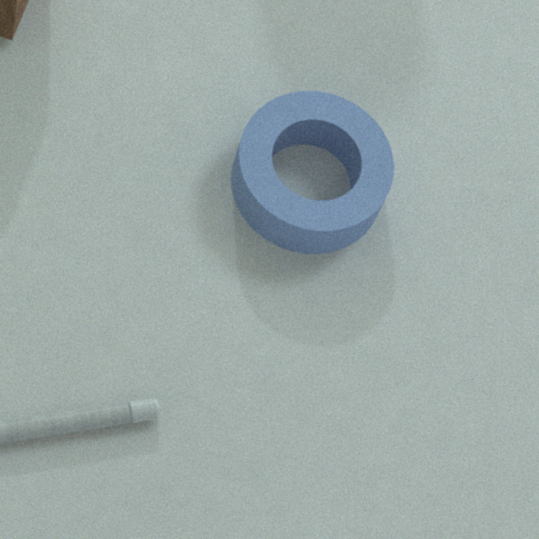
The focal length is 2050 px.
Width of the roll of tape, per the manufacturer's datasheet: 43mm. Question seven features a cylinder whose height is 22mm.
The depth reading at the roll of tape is 581mm.
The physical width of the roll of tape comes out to 43mm.
